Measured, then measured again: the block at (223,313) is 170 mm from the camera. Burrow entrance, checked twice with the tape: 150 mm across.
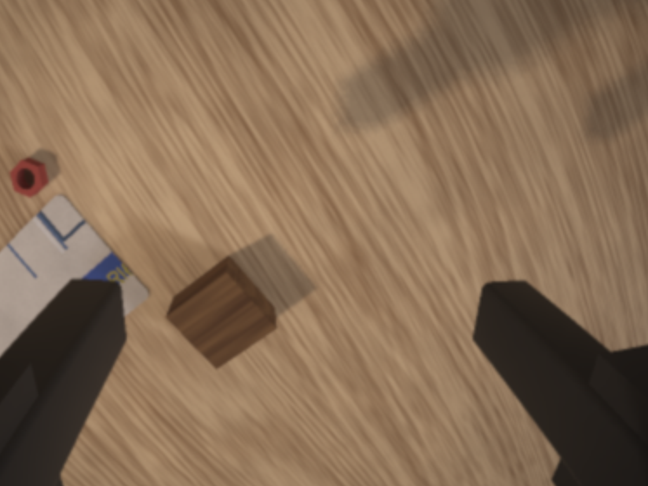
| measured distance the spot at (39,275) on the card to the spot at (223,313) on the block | 80 mm. |
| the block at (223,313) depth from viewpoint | 170 mm. |
